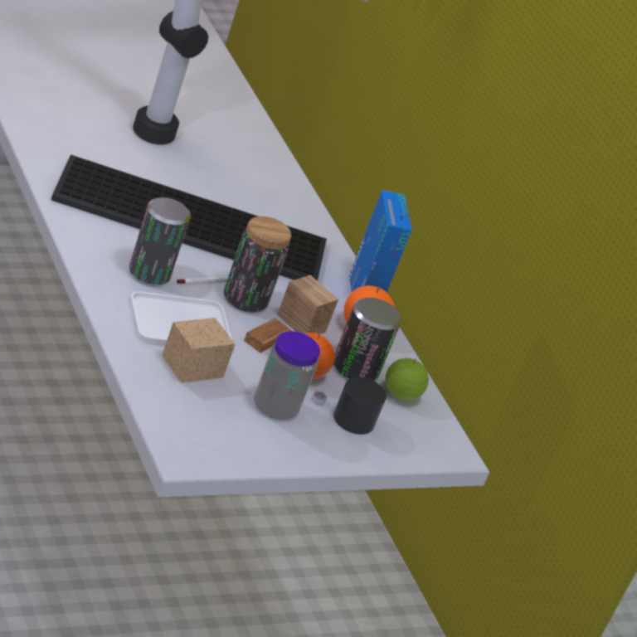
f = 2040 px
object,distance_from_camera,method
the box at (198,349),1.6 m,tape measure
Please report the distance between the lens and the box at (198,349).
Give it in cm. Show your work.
Distance from the camera = 160.0 cm (as stated)
There's nothing to calculate: the depth is 160.0 cm.
